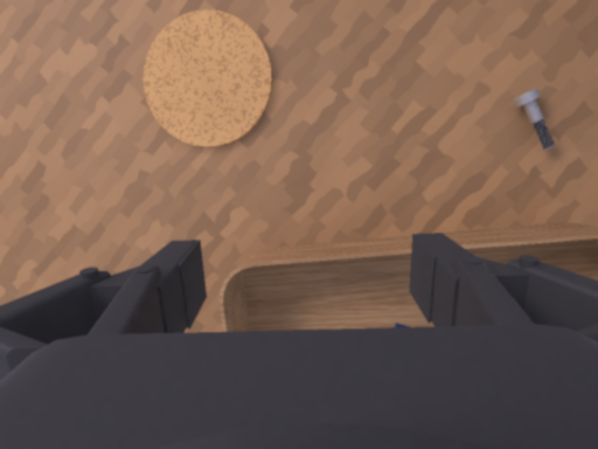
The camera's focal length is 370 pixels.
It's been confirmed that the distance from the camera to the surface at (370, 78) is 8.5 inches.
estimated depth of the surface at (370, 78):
8.5 inches
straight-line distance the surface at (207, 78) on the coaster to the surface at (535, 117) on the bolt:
7.3 inches
